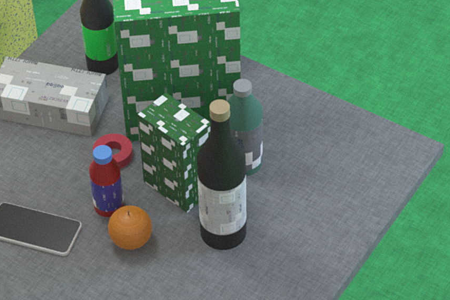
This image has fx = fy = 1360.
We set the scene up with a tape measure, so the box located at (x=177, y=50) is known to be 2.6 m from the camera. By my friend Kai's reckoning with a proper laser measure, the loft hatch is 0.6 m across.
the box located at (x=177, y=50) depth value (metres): 2.6
